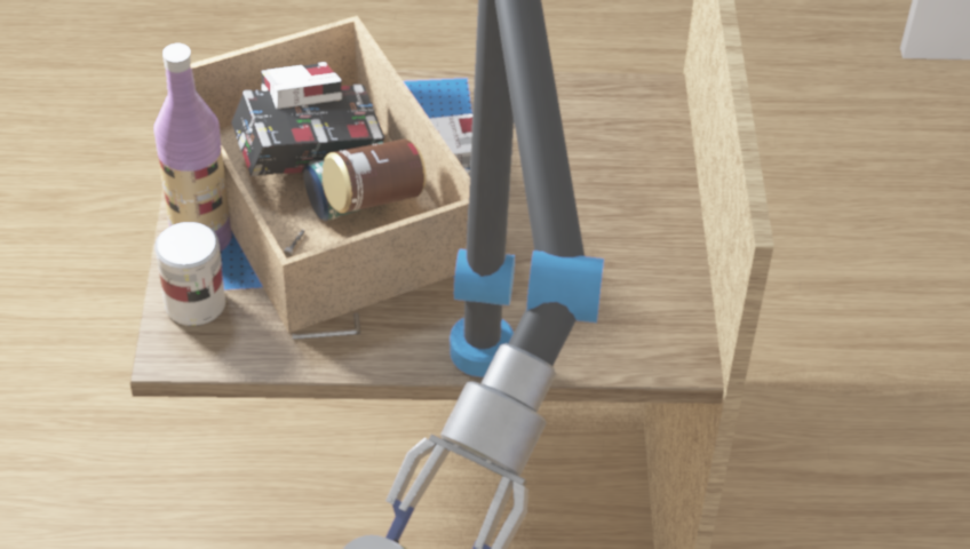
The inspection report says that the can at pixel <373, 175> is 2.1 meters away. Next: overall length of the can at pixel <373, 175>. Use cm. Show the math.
Distance from the camera = 210.0 cm (as stated)
Edges: (324, 185), (424, 165)
Apparent span = sqrt((424 - 324)**2 + (185 - 165)**2) = 102 px
Focal length ~ 1750 px
Actual span = distance from the camera * apparent span / focal length = 210.0 * 102 / 1750 = 12.2 cm
